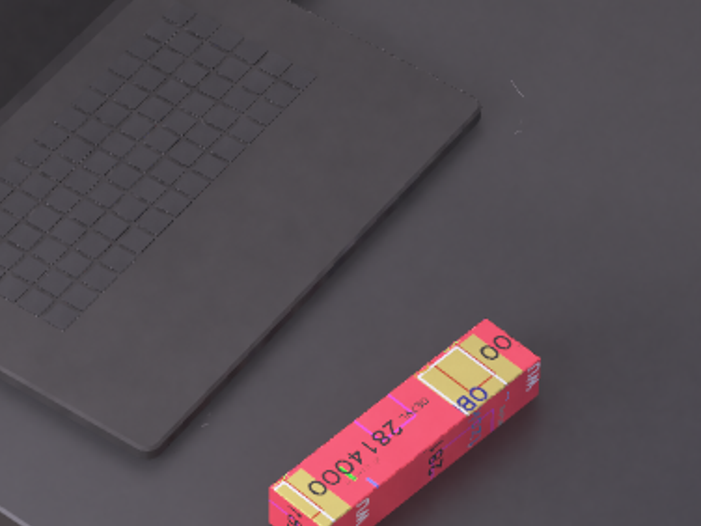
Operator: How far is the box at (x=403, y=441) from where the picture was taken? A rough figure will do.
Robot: 290 cm
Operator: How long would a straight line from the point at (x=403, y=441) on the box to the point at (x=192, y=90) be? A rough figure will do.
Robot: 33 cm
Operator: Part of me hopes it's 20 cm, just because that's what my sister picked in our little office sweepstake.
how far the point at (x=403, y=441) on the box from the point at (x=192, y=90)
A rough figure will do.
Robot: 33 cm
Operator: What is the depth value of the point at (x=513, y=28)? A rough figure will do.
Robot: 317 cm
